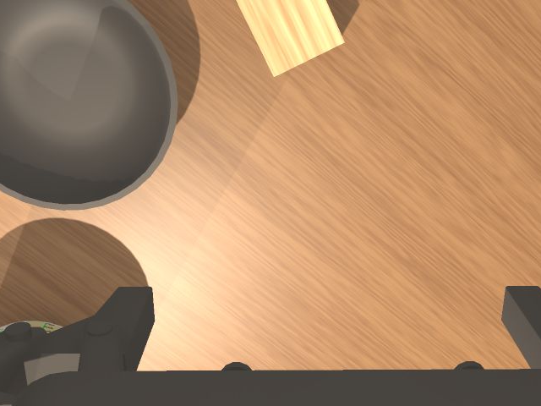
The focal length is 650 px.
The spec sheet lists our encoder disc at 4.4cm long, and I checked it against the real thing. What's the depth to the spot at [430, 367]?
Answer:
35.2cm.
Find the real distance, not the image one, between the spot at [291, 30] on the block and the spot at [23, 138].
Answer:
13.5cm.
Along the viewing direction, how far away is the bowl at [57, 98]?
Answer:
30.3cm.
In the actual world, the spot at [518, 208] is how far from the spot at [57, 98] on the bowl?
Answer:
22.8cm.
